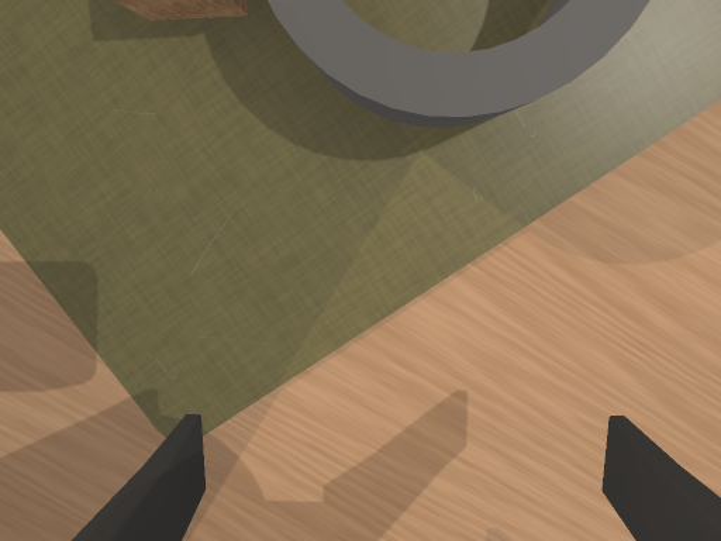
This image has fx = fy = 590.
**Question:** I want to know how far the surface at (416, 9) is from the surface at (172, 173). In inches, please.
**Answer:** The surface at (416, 9) and the surface at (172, 173) are 4 inches apart.

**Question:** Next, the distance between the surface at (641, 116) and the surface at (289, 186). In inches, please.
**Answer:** The surface at (641, 116) and the surface at (289, 186) are 5 inches apart.

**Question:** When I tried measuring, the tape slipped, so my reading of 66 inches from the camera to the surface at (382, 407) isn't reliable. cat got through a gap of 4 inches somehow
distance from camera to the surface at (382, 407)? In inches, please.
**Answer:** The camera is separated from the surface at (382, 407) by 9 inches.

